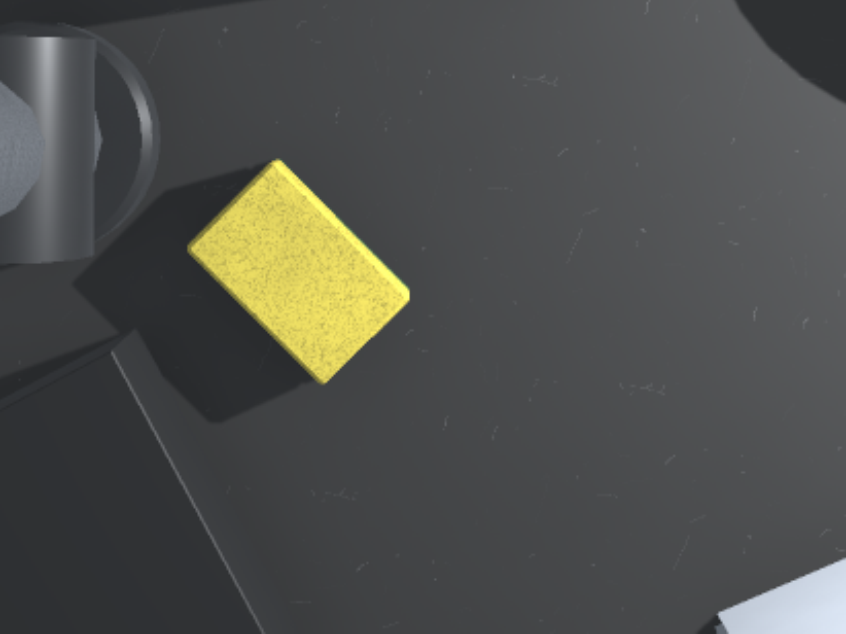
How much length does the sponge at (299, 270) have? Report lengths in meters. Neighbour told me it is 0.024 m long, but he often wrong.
I'd say 0.088 m.
